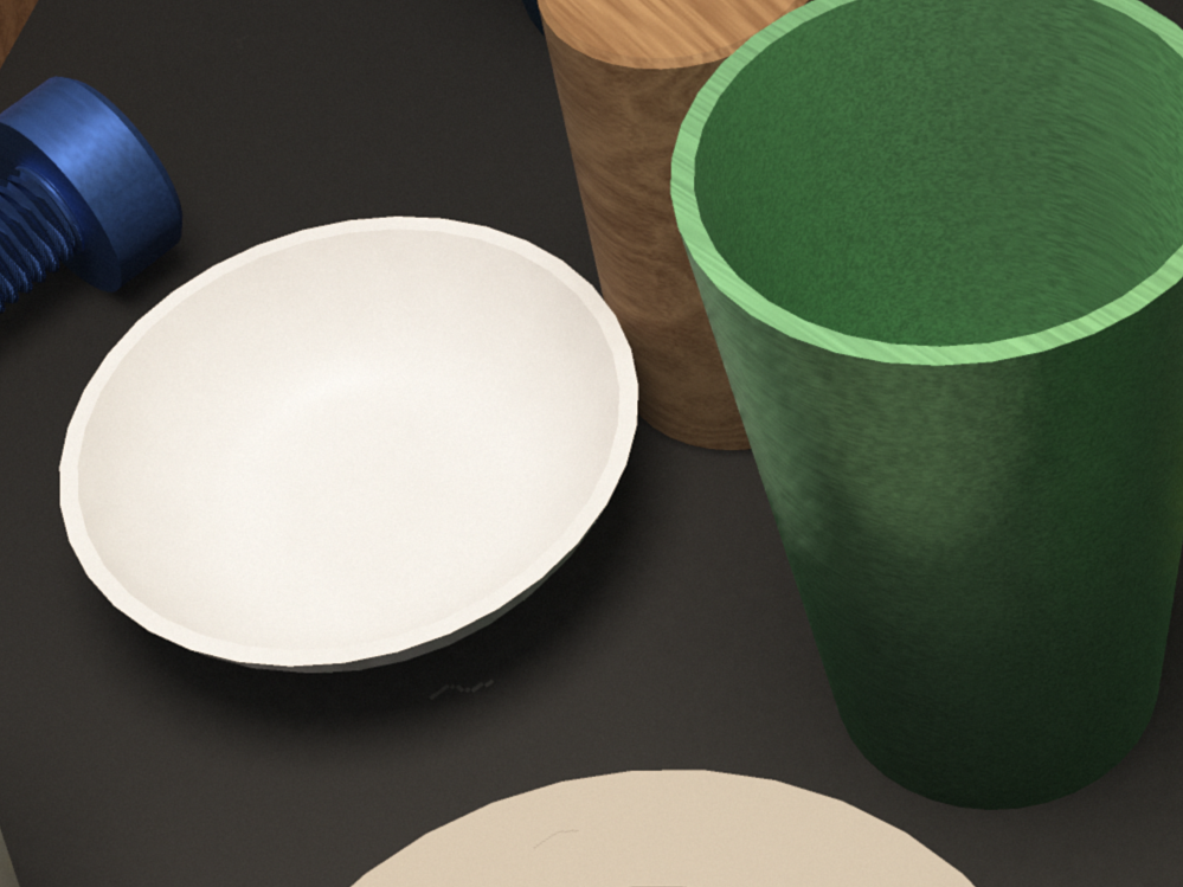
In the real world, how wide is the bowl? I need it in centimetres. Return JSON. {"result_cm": 9.6}
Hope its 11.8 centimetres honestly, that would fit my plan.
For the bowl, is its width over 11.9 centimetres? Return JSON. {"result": false}
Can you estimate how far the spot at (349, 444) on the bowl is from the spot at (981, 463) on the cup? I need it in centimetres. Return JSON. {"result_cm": 16.6}
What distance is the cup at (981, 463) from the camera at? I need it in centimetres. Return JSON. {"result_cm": 35.3}
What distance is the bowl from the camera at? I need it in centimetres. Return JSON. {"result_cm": 49}
